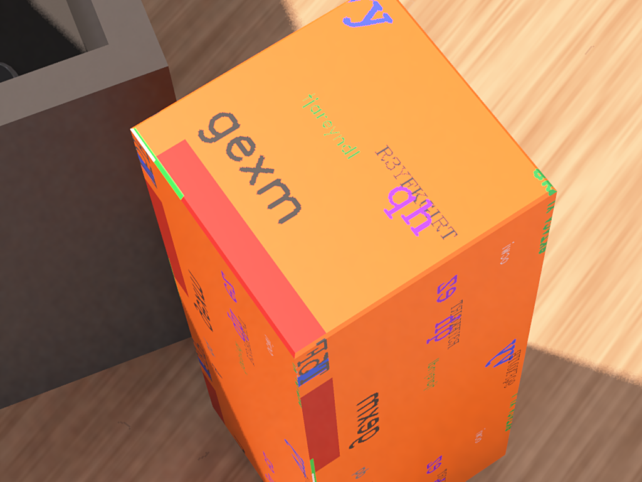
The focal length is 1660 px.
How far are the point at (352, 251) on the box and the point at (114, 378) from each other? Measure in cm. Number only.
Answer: 21.6
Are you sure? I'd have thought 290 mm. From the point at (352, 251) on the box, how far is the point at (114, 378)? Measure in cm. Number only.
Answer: 21.6
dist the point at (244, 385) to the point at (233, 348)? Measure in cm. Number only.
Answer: 2.4
